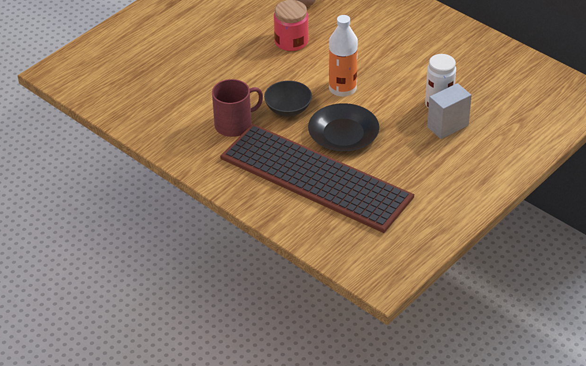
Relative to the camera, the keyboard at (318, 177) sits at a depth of 3.1 m.
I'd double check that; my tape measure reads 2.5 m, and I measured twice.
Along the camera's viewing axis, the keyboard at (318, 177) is 2.5 m out.
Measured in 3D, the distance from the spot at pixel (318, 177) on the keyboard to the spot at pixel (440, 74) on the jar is 0.3 m.
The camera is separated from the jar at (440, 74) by 2.6 m.
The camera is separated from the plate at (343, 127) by 2.6 m.
